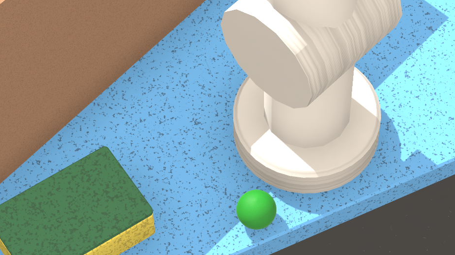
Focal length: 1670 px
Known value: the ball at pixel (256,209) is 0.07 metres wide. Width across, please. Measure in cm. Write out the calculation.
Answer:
Actual size ≈ 7.0 cm, as given
No estimate is needed, so the answer is 7.0 cm.
